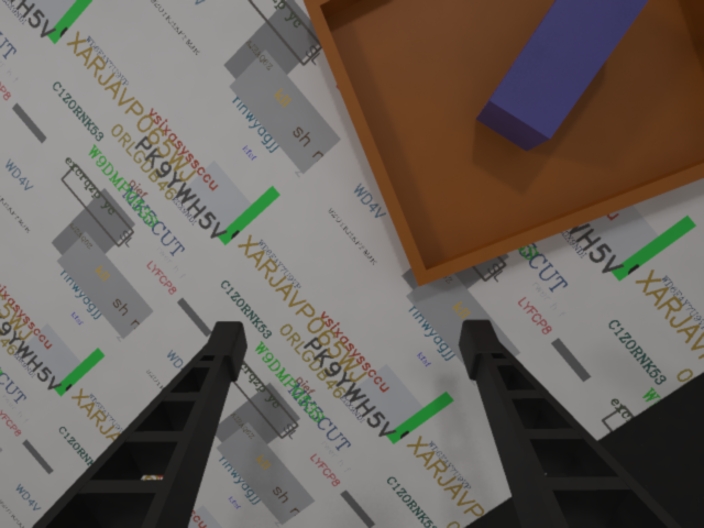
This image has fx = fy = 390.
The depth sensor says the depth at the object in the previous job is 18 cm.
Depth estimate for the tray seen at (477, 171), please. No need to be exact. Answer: Maybe 20 cm.
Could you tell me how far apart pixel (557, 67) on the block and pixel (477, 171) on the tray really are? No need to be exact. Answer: Roughly 6 cm in a straight line.
